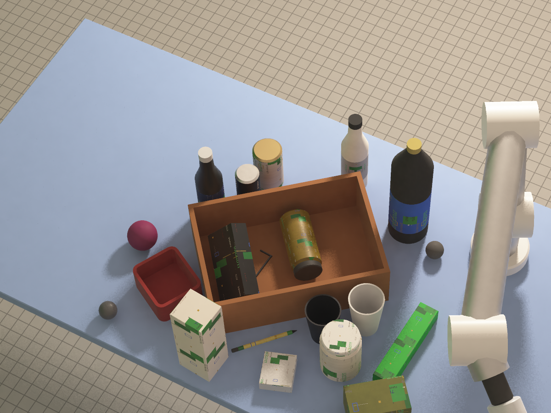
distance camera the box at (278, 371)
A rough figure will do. That's 2.9 m.
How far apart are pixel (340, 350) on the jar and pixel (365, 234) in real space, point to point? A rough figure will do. ~0.4 m
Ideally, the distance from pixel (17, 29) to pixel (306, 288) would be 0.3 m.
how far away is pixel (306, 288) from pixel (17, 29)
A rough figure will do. Roughly 1.9 m.
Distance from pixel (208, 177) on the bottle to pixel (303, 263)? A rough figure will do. Straight line: 0.3 m.
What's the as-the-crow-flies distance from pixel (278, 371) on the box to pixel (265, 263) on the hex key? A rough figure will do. 0.3 m
